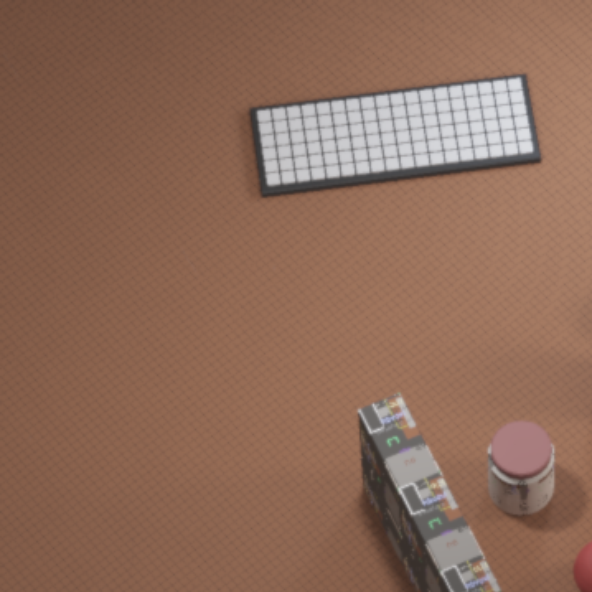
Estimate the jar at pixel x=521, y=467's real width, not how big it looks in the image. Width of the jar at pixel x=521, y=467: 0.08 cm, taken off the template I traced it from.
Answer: About 0.08 m, going by the photo. Is 0.08 cm a typo?
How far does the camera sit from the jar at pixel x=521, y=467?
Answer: It's 4.77 m away.
